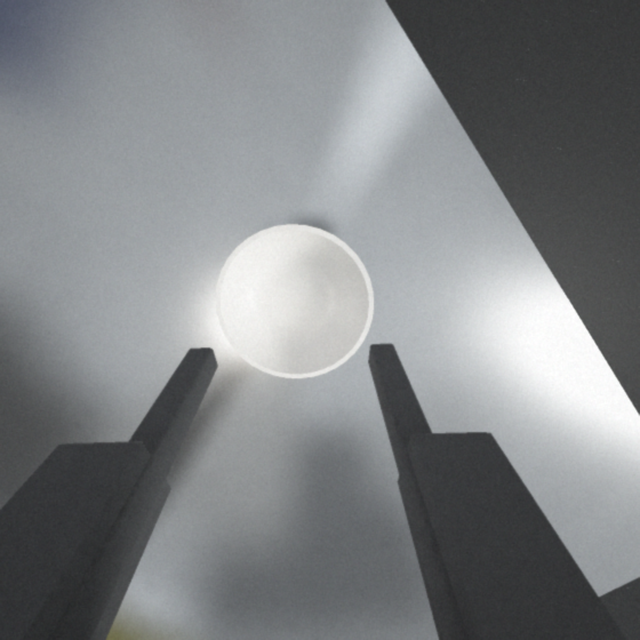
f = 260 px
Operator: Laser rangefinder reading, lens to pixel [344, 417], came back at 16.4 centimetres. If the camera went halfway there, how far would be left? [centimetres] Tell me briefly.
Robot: That would be 8.2 centimetres.
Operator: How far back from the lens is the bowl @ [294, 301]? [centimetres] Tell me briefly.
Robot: That's 13.8 centimetres.
